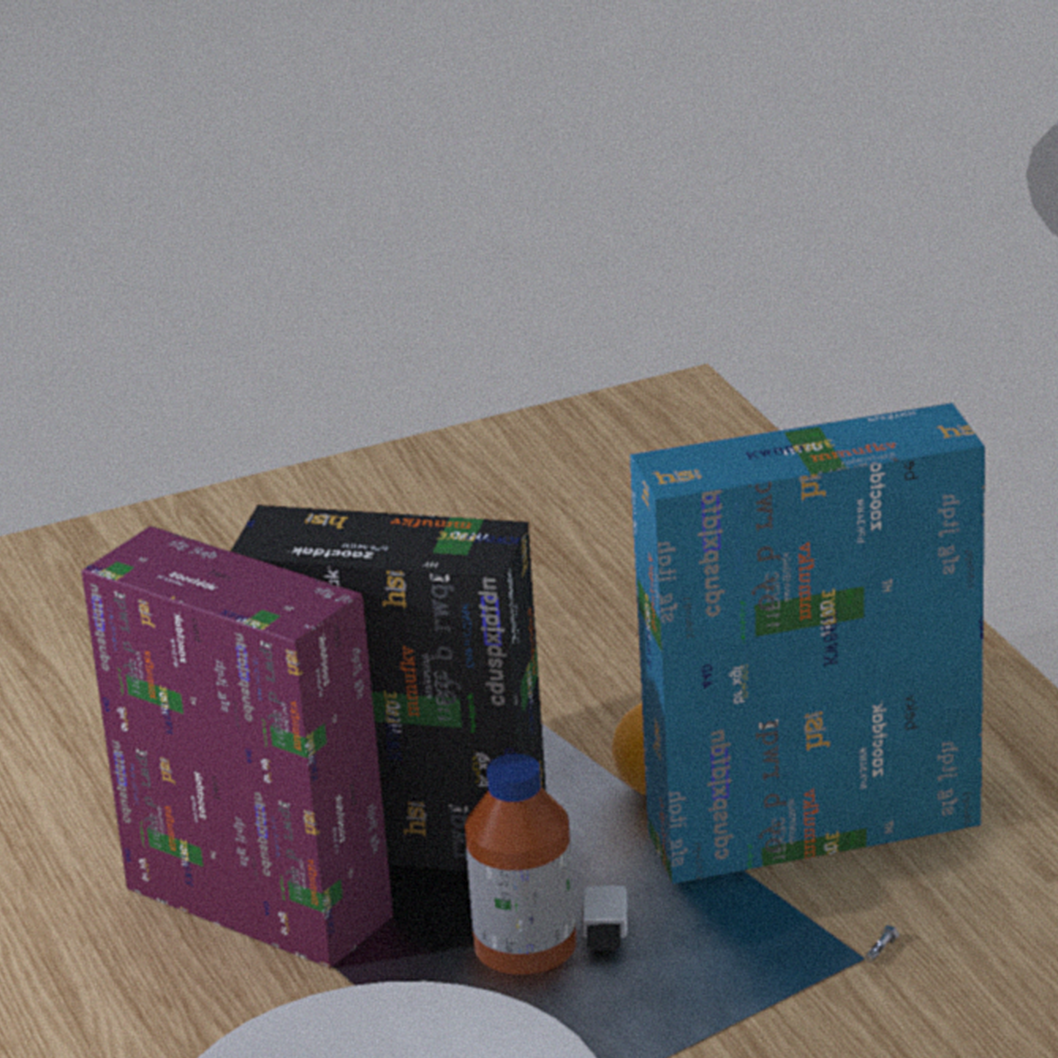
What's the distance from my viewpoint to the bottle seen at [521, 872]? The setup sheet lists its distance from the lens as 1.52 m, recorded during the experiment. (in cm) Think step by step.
Depth = 152.0 cm (your figure)
So the depth is 152.0 cm.
